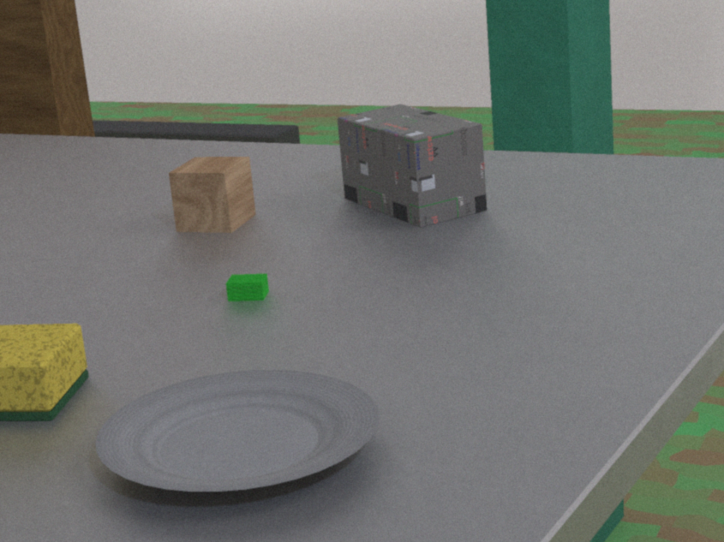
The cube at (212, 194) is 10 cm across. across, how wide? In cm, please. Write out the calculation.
Actual size ≈ 10.0 cm (from the question)
There's nothing to calculate: the width is 10.0 cm.
